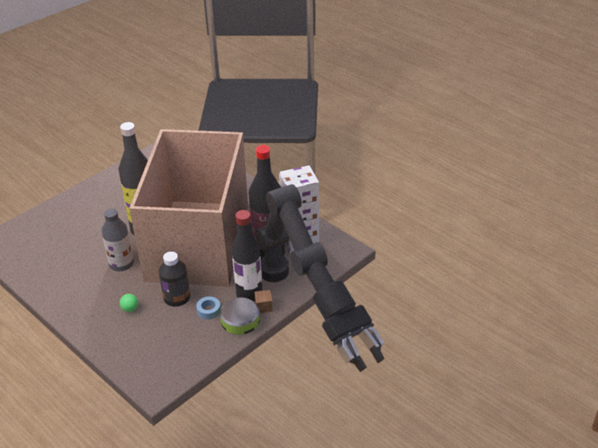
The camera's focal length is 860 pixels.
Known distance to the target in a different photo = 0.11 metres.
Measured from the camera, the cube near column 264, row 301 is 1.87 metres away.
